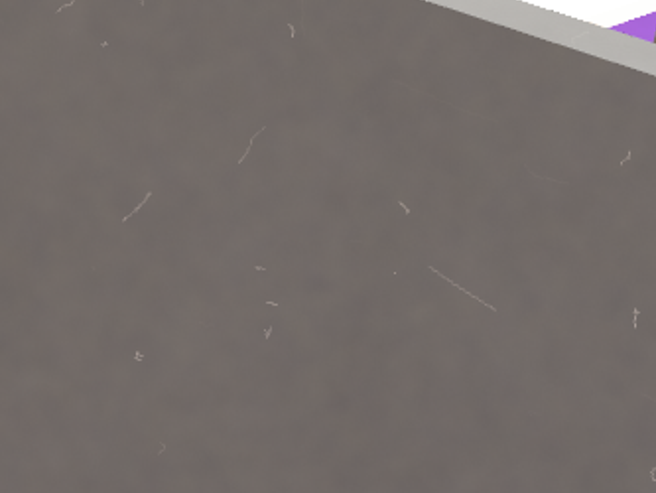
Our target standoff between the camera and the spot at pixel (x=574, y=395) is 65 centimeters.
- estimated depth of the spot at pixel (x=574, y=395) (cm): 70.4
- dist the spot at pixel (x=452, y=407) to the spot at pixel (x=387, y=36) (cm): 8.5
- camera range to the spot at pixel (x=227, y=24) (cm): 71.5
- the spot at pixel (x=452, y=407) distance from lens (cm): 71.8
